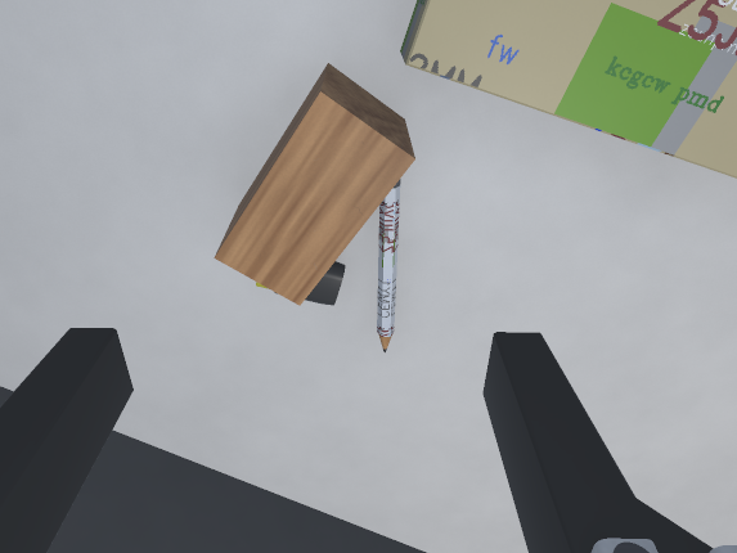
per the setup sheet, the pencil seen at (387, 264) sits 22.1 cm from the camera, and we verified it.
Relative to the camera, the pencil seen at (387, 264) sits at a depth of 22.1 cm.
